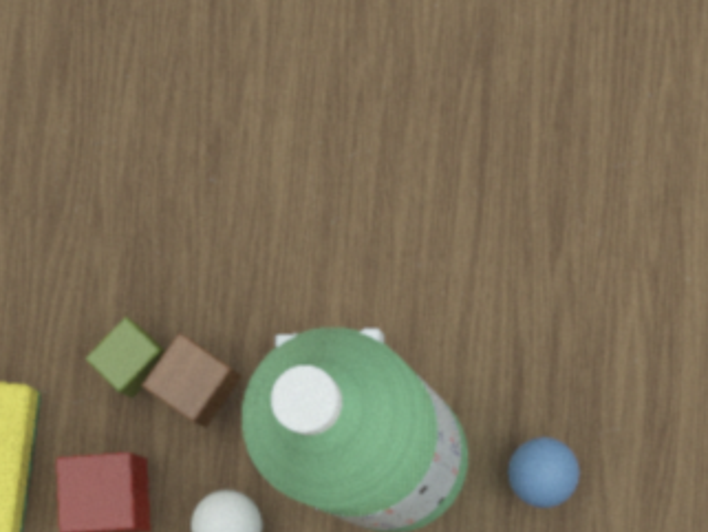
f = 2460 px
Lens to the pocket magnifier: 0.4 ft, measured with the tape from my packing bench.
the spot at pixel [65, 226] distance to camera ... 4.9 ft
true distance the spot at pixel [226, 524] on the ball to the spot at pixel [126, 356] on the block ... 0.4 ft
